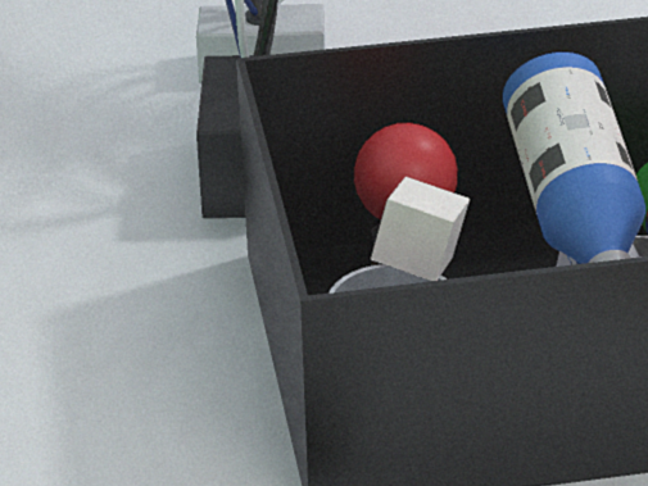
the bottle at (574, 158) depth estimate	1.41 metres
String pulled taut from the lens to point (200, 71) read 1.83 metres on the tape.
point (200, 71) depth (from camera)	1.83 metres
